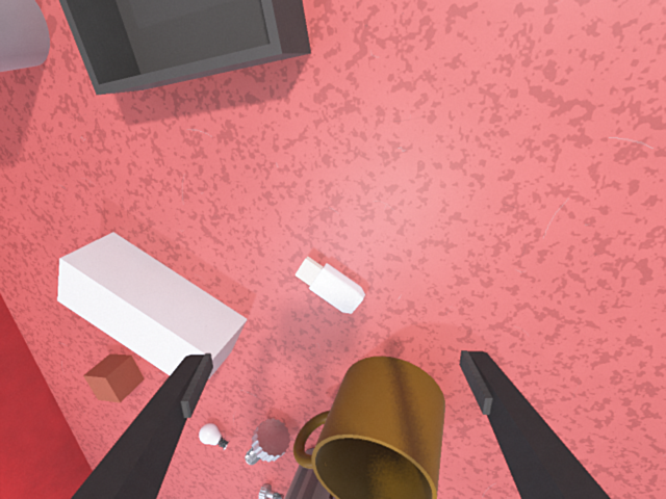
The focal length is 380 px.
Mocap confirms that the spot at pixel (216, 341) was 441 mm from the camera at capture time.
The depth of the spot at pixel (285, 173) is 374 mm.
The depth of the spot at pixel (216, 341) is 441 mm.
